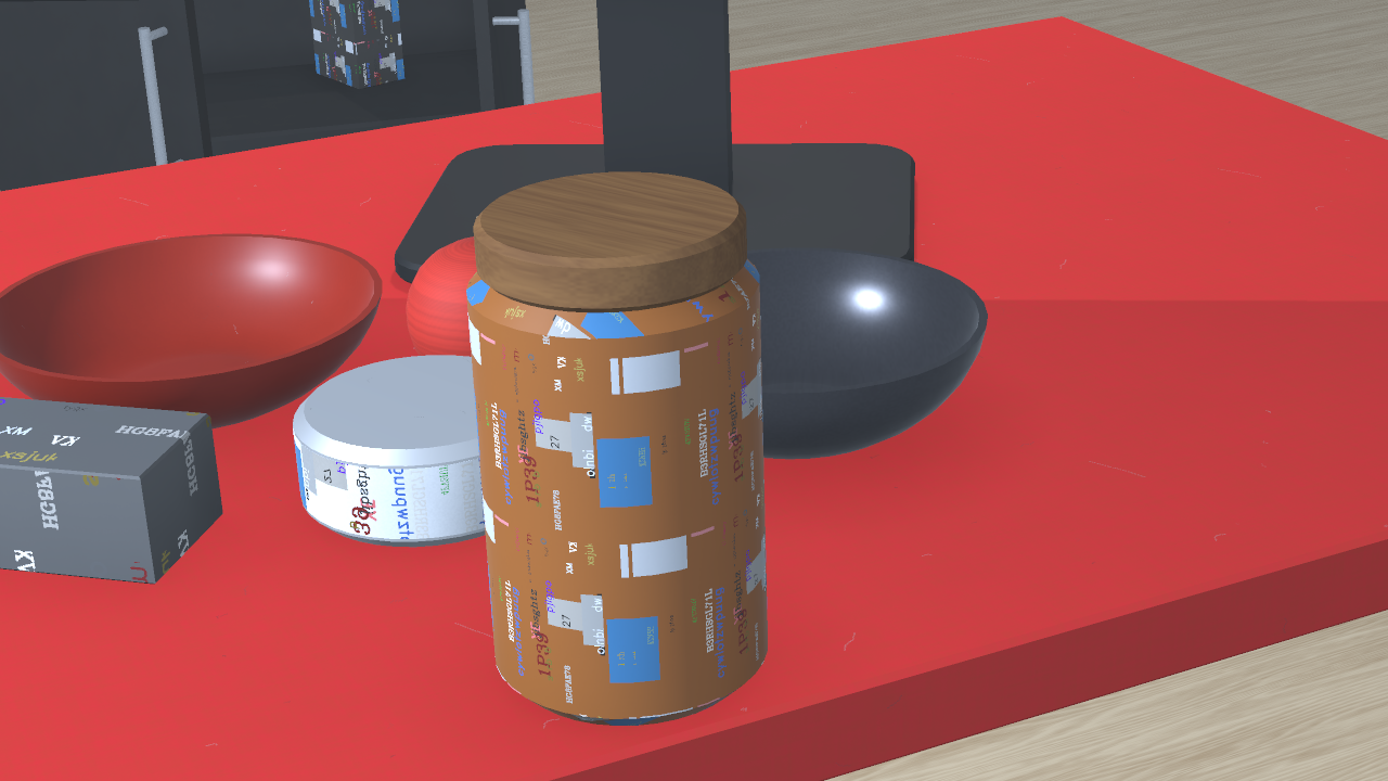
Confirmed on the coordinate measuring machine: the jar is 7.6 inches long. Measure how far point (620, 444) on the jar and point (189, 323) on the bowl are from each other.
17.7 inches

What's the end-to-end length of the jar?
7.6 inches

